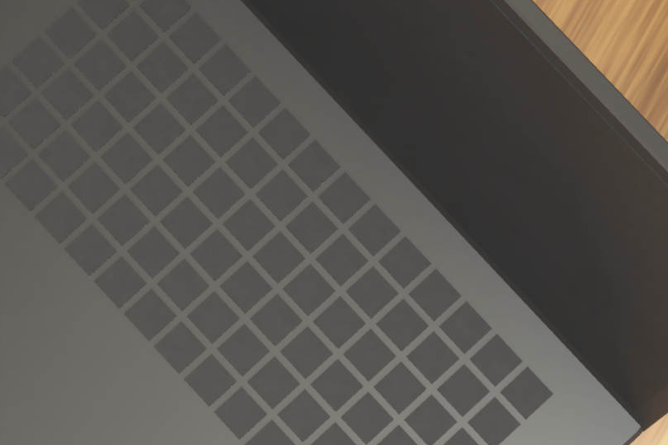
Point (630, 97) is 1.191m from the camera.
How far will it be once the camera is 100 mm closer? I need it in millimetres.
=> 1091 mm
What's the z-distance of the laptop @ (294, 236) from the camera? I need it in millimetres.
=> approx. 1170 mm
